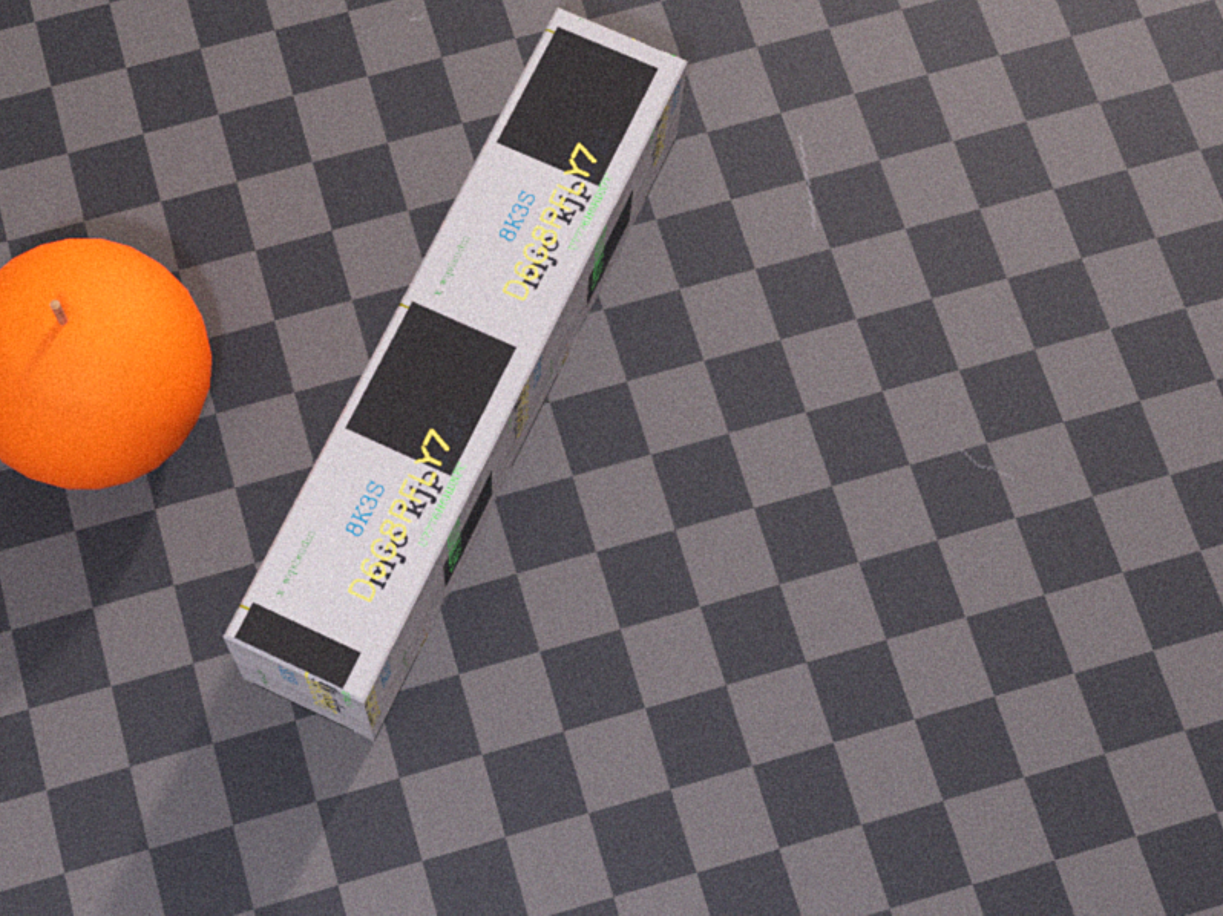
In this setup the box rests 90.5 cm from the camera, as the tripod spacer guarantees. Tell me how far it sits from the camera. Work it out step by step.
Distance = 90.5 cm (your figure)
No estimate is needed, so the answer is 90.5 cm.
